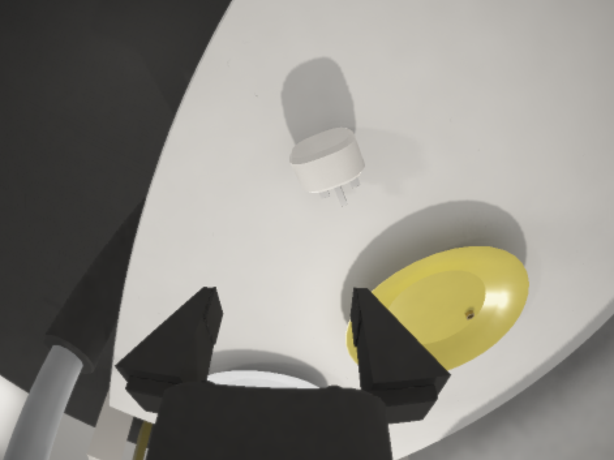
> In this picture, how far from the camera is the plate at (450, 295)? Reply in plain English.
The depth is 28.5 centimetres.
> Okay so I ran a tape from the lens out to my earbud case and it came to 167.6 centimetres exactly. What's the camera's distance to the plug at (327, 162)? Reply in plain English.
I'd say 17.1 centimetres.
